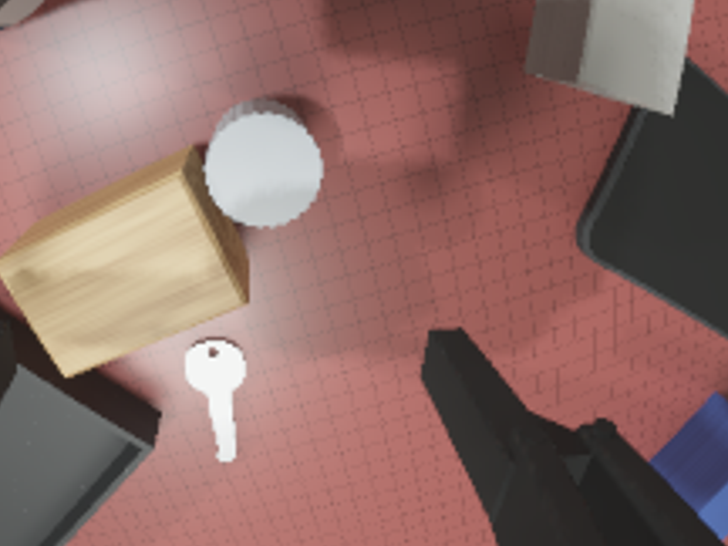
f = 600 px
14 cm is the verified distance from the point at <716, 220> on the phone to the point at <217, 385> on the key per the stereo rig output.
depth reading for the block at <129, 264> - 10 cm.
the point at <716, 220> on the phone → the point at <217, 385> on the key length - 14 cm.
